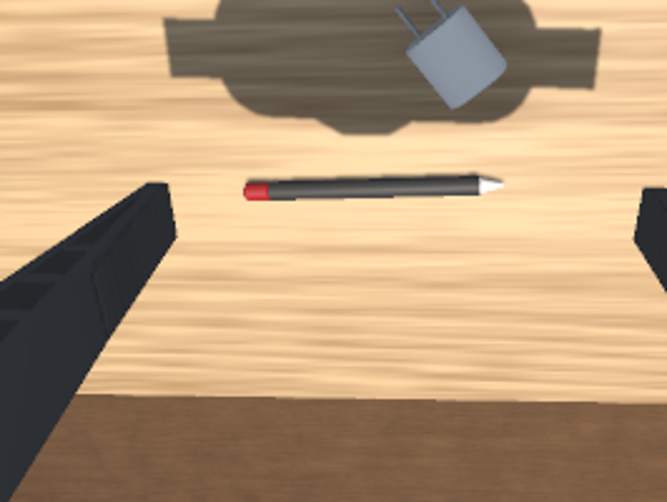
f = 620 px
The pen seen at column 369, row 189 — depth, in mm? Around 271 mm.
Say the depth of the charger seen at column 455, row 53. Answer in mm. The depth is 222 mm.
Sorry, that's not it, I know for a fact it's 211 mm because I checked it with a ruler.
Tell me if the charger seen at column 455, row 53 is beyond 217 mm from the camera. No.
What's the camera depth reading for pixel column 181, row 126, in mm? Depth: 267 mm.
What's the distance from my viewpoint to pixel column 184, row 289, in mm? 308 mm.
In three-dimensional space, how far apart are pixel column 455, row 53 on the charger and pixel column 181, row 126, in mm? I get 122 mm.
